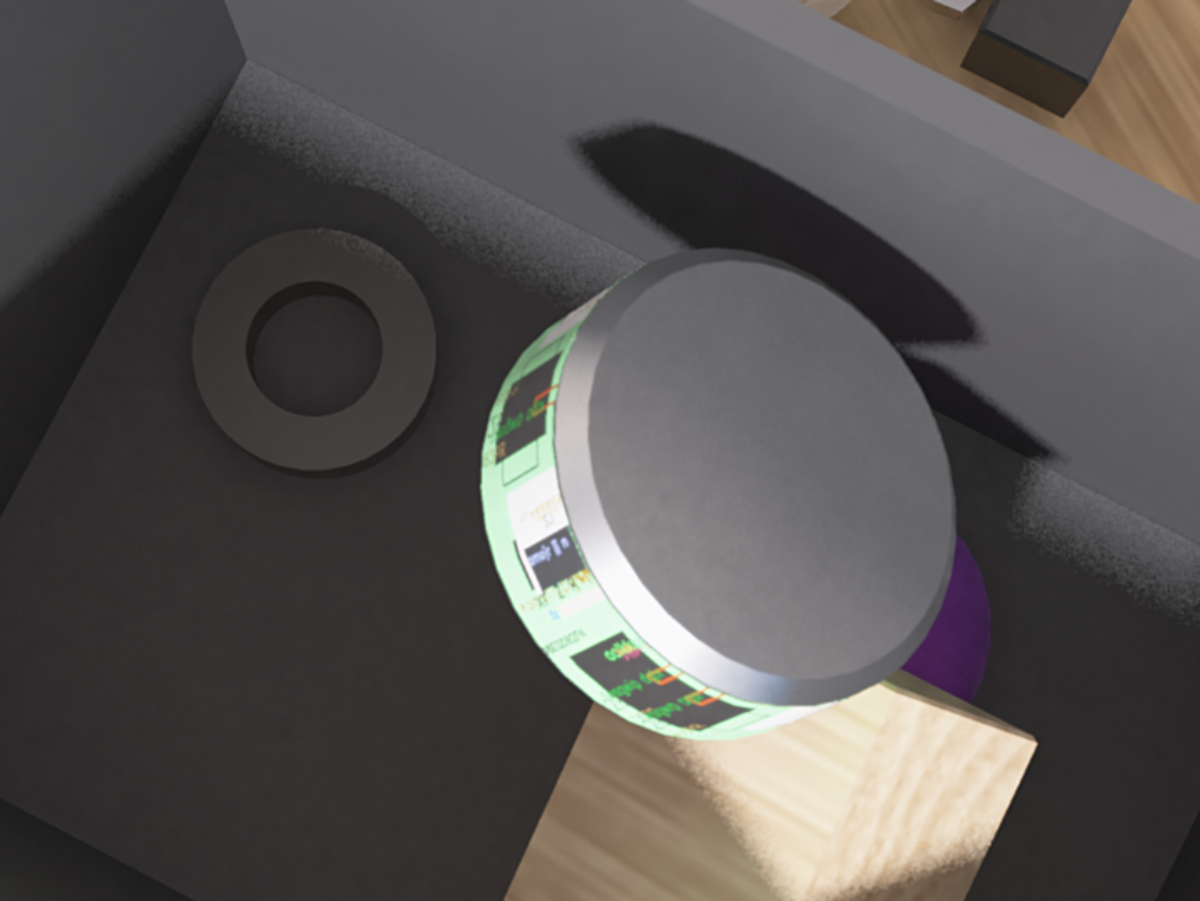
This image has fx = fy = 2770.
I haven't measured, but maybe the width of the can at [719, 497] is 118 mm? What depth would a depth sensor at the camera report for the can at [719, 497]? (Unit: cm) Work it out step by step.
Real size ≈ 8.7 cm
Endpoints: (511, 599), (923, 393)
Apparent size = sqrt((923 - 511)^2 + (599 - 393)^2) = 461 px
Distance from the camera = focal length * real size / apparent size = 2770 * 8.7 / 461 = 52.3 cm
